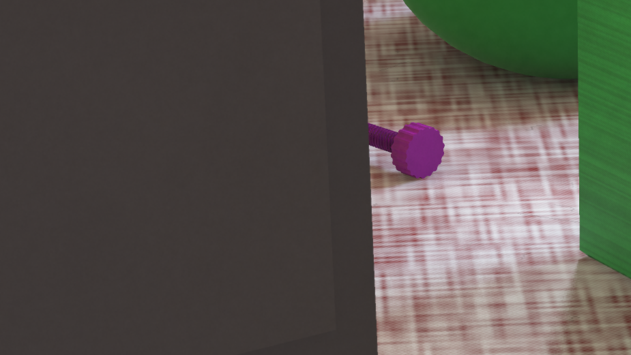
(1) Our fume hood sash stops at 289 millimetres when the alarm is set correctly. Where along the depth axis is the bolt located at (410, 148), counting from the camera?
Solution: Close to 836 millimetres.
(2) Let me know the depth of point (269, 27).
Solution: Estimated at 422 millimetres.
